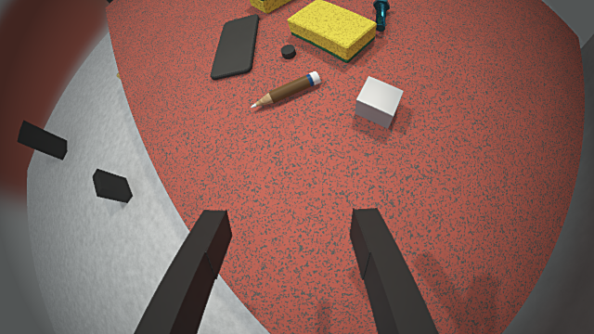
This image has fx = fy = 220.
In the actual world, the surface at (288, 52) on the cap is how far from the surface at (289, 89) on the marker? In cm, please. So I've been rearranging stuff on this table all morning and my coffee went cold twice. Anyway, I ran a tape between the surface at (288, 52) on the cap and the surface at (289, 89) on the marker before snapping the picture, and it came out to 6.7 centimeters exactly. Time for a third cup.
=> 6.7 centimetres.
